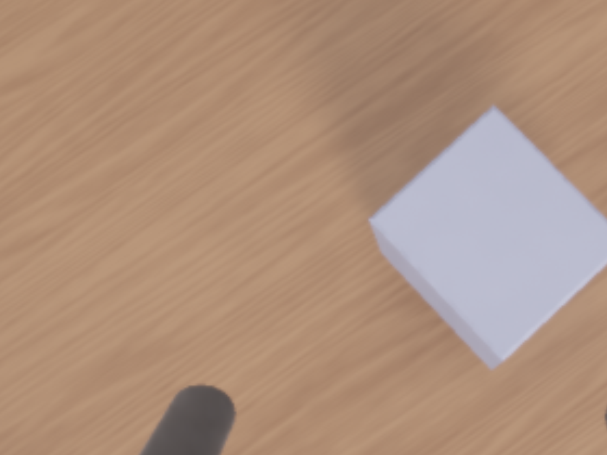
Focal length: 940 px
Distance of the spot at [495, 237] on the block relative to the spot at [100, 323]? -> 15.6 centimetres
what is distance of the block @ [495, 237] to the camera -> 27.2 centimetres
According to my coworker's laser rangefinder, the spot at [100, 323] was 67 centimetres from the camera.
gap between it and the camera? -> 67 centimetres
